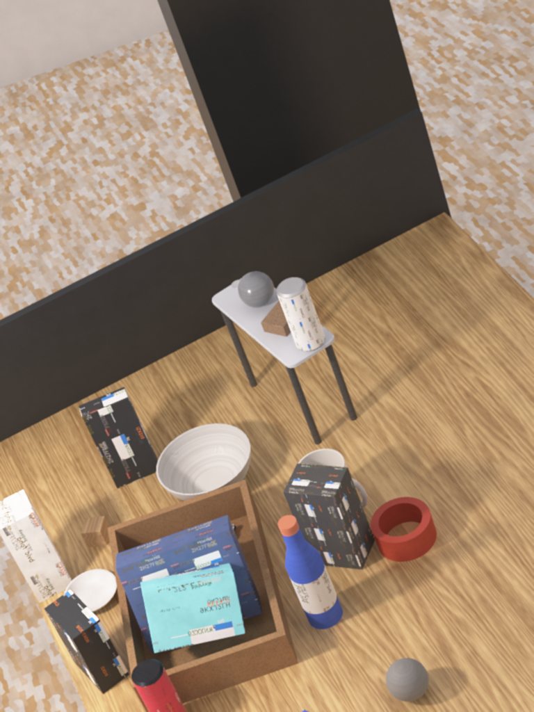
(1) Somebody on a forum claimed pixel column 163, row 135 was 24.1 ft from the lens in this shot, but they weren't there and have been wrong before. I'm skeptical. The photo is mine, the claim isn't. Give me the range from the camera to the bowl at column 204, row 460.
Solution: 10.7 ft
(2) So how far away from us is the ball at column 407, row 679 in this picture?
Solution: 8.8 ft
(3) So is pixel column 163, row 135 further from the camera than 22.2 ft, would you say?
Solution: No
